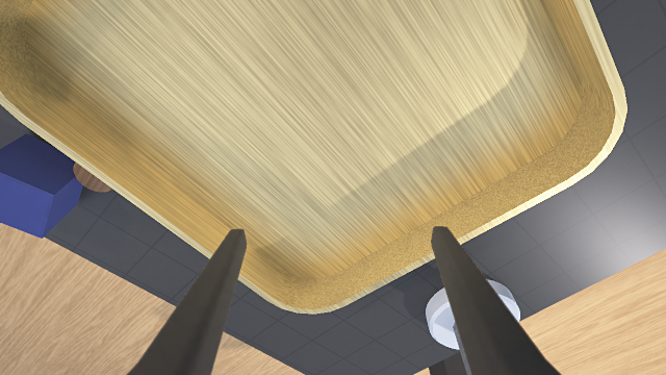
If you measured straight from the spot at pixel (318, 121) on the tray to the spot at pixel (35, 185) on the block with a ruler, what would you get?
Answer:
approx 7.8 in
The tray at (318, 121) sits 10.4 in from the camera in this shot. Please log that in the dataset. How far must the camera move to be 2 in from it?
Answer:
Going by the figure you gave, it's 8.4 in.
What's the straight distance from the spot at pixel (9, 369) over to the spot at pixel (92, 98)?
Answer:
Straight line: 95.6 in.
